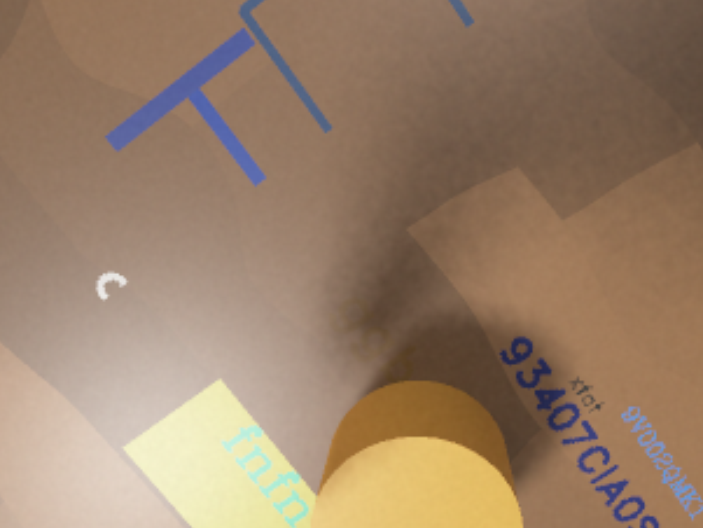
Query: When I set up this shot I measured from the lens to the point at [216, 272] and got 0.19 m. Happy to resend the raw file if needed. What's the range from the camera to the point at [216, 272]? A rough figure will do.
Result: From what you told me, 0.19 m.
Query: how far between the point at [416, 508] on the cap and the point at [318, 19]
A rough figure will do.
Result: Straight line: 0.09 m.
